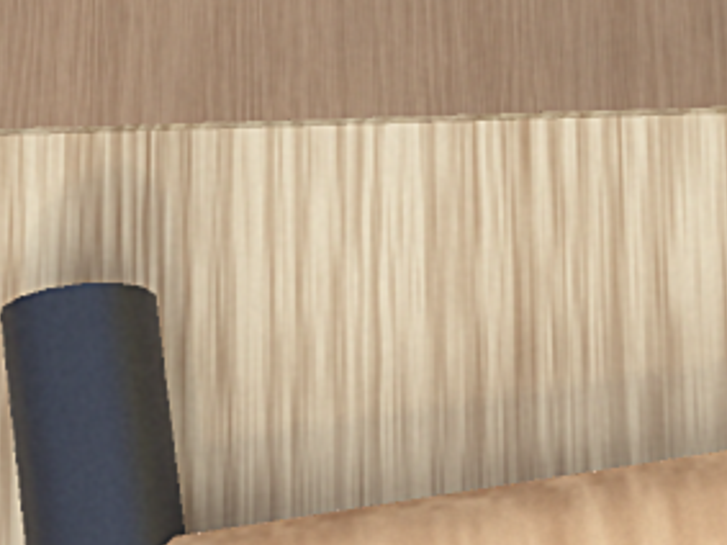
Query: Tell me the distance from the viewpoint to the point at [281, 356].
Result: 0.504 m
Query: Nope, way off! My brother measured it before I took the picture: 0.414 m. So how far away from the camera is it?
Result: 0.414 m
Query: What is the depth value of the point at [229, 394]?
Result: 0.413 m
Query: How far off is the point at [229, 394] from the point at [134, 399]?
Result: 0.022 m
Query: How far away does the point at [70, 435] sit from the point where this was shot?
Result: 0.391 m
